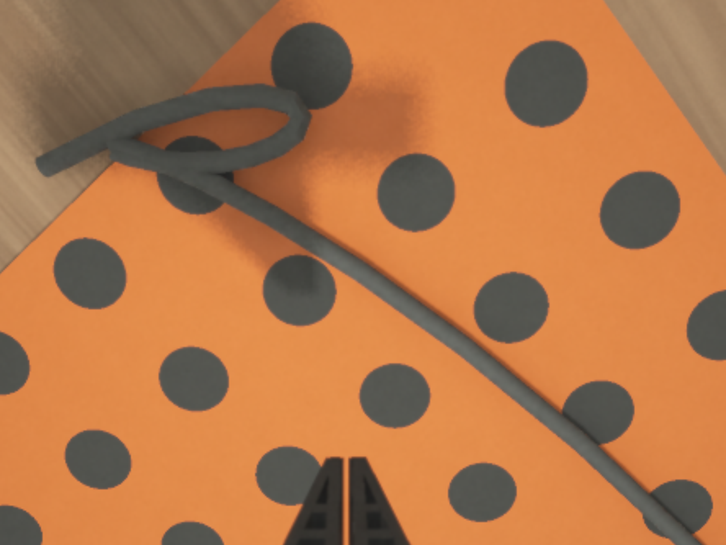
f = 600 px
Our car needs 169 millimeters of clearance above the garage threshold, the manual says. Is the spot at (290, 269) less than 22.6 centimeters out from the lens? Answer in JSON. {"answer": true}
